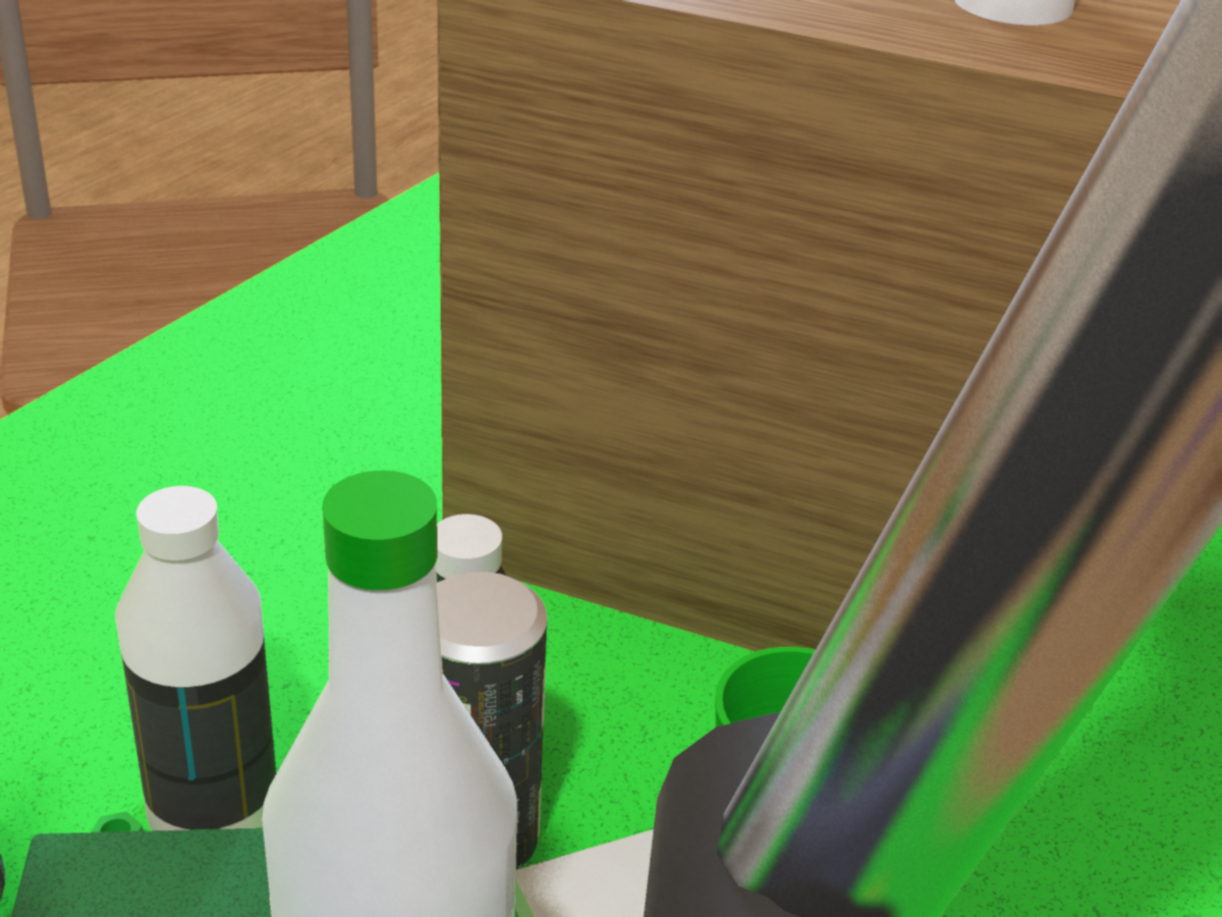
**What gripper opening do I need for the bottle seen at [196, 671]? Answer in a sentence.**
I'd say 55 millimetres.

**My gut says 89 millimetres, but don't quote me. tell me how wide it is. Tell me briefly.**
Roughly 55 millimetres.

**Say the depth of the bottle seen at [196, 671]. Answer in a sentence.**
It's 674 millimetres away.

